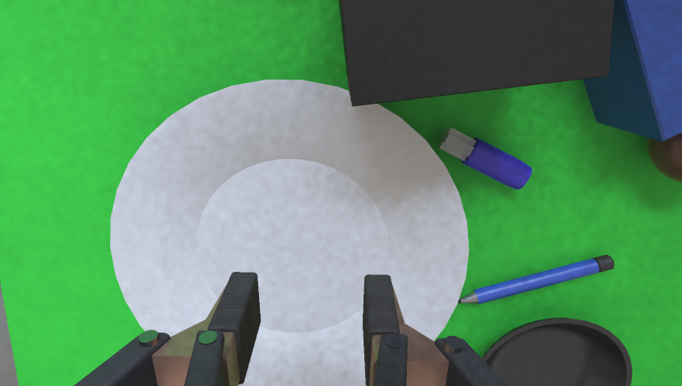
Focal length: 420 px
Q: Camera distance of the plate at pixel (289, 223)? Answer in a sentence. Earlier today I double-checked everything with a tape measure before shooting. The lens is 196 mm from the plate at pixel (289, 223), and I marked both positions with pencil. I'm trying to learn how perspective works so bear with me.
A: The range from the camera to the plate at pixel (289, 223) is 196 mm.
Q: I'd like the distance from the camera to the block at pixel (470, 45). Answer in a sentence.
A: The camera is separated from the block at pixel (470, 45) by 110 mm.
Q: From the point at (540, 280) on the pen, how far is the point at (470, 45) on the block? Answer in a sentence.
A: Taking depth into account, the point at (540, 280) on the pen and the point at (470, 45) on the block are 136 mm apart.
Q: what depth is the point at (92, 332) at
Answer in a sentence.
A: In camera coordinates, the point at (92, 332) has a depth of 219 mm.
